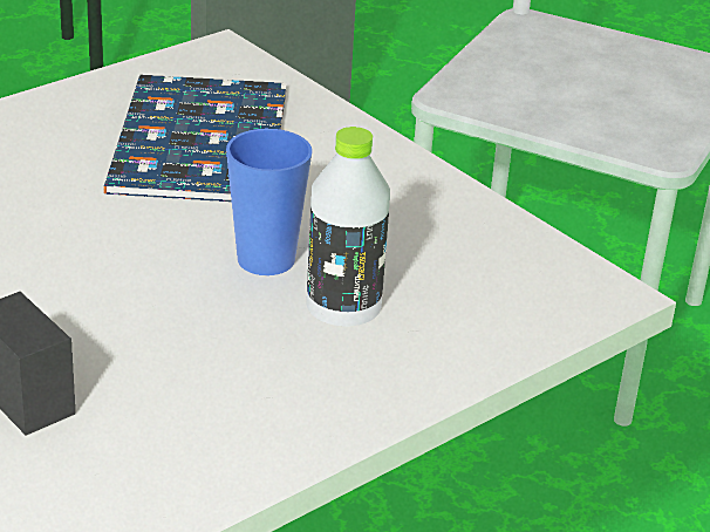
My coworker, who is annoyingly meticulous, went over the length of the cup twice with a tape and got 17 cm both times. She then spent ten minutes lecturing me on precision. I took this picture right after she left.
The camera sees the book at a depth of 211 cm.
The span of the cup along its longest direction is 17 cm.
